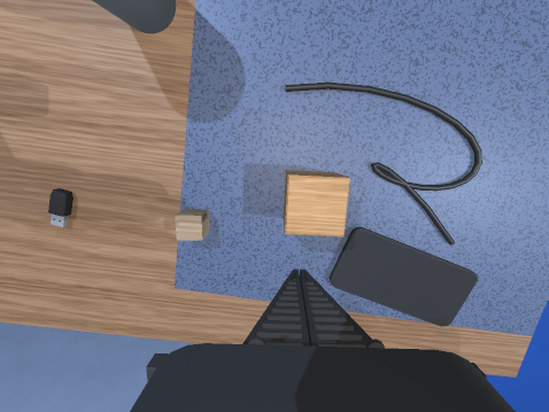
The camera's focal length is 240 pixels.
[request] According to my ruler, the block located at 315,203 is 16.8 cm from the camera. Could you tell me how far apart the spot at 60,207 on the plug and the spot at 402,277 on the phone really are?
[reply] It comes to 30.3 cm.
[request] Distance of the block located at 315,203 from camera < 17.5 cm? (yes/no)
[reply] Yes.
